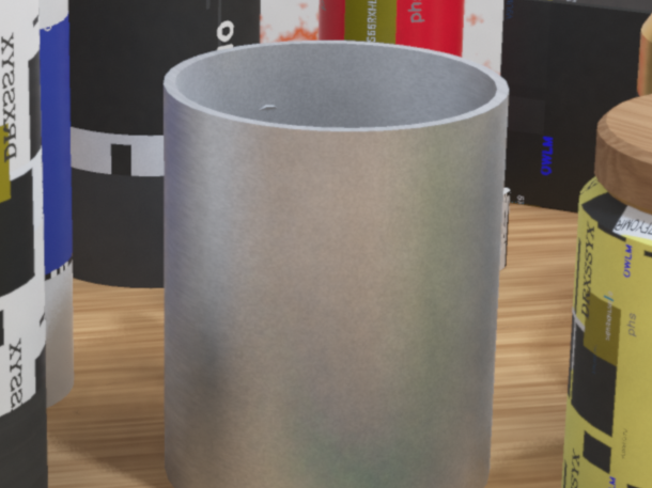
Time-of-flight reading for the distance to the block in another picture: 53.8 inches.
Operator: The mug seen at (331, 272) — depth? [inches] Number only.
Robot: 22.5
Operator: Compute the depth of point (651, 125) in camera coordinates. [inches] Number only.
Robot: 21.4
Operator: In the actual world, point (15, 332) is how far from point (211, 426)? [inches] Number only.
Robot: 2.5
